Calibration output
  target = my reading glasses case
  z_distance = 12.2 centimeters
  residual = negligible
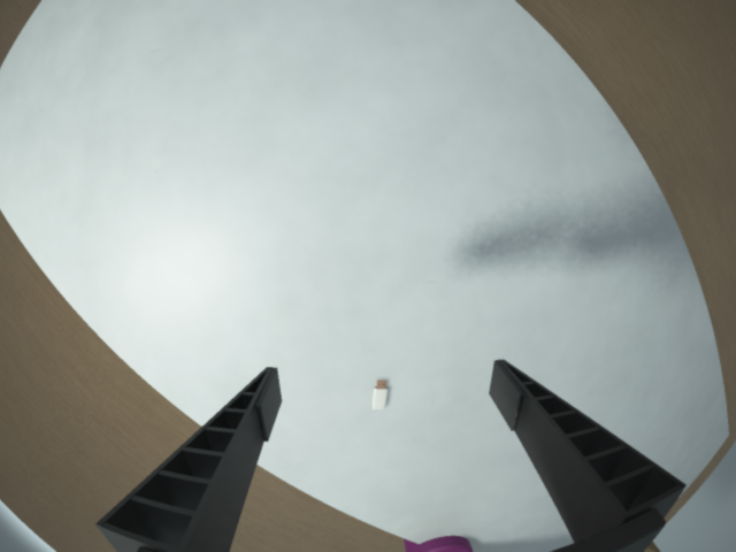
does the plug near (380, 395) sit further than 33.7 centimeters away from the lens No.
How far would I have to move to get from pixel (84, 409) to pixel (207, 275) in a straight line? About 175.4 centimeters.
